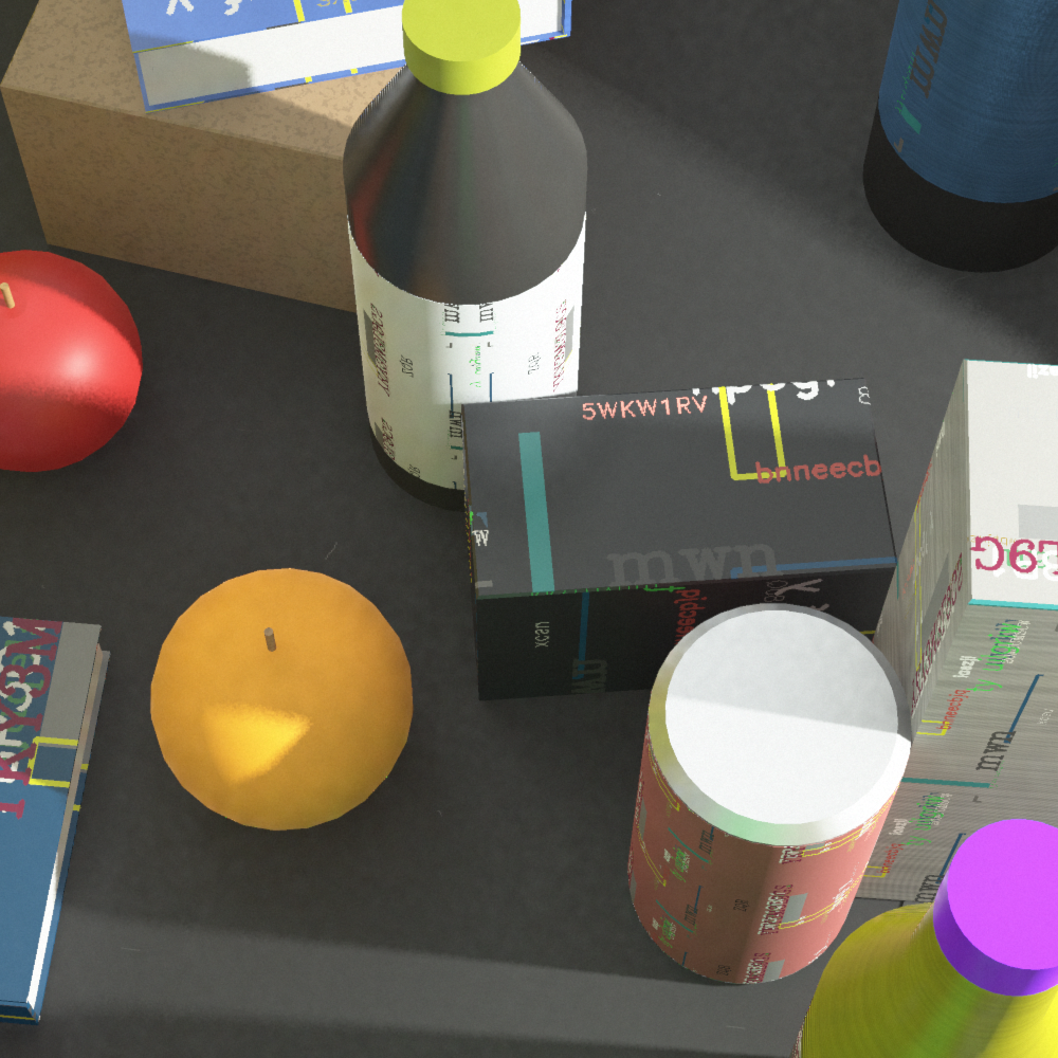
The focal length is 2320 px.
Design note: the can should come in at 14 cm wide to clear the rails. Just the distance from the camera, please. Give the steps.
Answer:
Actual span ≈ 6.6 cm
Endpoints: (639, 777), (887, 810)
Span in pixels = √((887 − 639)² + (810 − 777)²) = 250 px
Depth = focal length × actual span ÷ span in pixels = 2320 × 6.6 ÷ 250 = 61.2 cm
